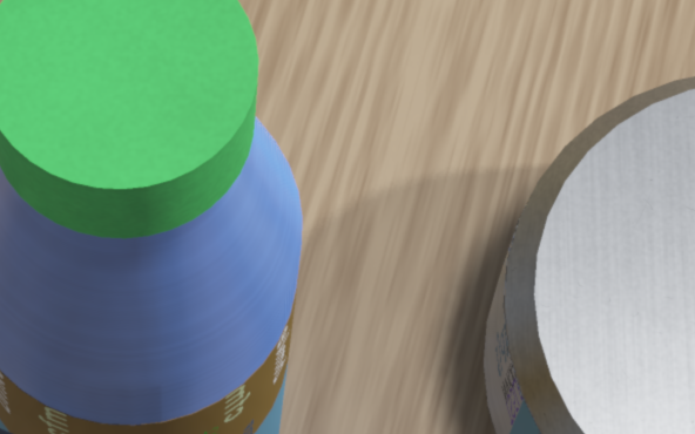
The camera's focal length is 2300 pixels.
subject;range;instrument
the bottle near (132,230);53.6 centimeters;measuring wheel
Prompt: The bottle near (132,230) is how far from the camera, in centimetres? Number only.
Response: 53.6

